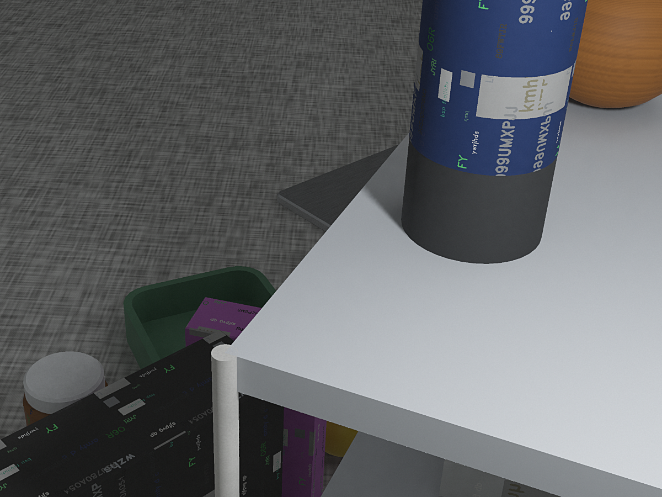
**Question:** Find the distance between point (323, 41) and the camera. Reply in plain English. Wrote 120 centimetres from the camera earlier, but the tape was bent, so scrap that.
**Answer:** It's 158.9 centimetres away.

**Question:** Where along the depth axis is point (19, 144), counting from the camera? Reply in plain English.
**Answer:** 121.9 centimetres, roughly.

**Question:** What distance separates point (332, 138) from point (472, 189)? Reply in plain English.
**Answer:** That's roughly 92.3 centimetres.

